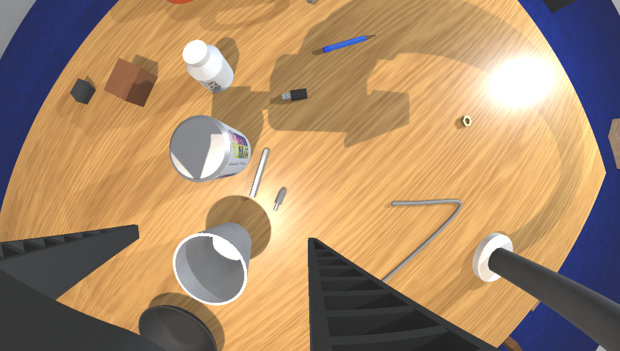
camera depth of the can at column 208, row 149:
23.5 cm
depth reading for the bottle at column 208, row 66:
27.1 cm
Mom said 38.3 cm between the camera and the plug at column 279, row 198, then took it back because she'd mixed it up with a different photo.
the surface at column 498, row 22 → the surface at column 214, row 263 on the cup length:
66.4 cm
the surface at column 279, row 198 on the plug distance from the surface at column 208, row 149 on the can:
14.1 cm
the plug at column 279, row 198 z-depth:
35.3 cm
